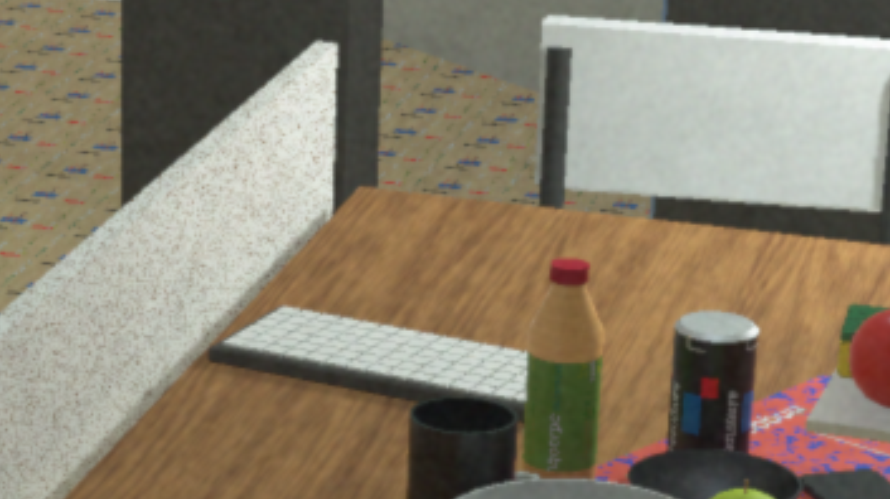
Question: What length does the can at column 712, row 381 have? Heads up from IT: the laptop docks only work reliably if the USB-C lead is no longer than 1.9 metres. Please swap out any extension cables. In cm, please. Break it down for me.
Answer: Distance: about 266.6 cm
Opposite edges: (708, 447), (717, 314)
Size in the image = sqrt((717 - 708)^2 + (447 - 314)^2) = 133 px
Focal length: about 3400 px
Real size = distance * size in the image / focal length = 266.6 * 133 / 3400 = 10.4 cm
